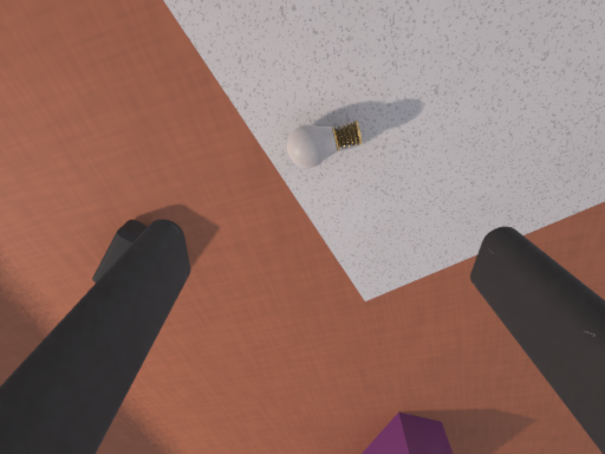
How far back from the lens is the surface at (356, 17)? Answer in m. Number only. 0.13
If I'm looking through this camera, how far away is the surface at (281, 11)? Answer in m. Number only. 0.129
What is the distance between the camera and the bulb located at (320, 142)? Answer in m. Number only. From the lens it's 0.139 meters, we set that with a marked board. 0.139
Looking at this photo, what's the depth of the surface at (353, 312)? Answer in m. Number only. 0.216
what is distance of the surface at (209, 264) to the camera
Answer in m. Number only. 0.197
